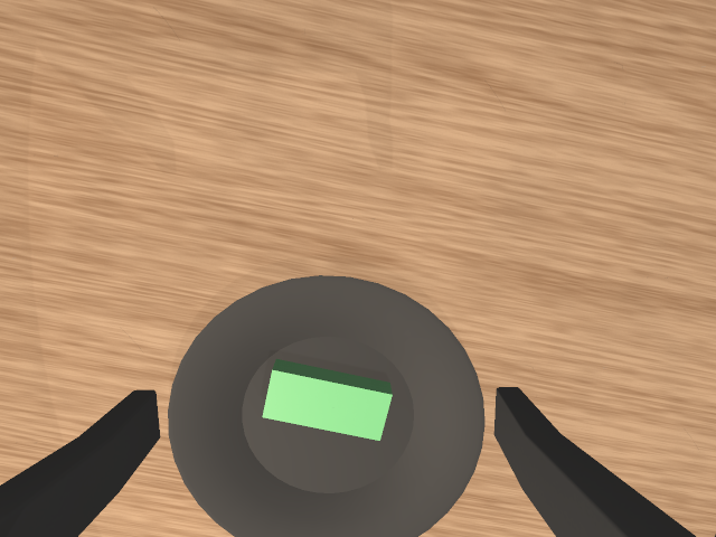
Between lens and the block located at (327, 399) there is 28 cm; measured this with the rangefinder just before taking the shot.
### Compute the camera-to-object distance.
28 cm

